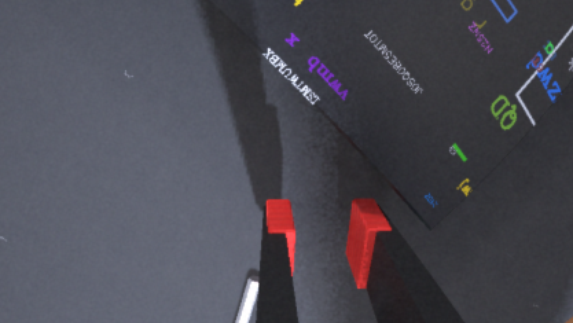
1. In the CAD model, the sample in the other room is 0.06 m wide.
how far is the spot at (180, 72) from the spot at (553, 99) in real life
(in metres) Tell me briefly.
A string stretched from the spot at (553, 99) to the spot at (180, 72) would measure 0.106 m.
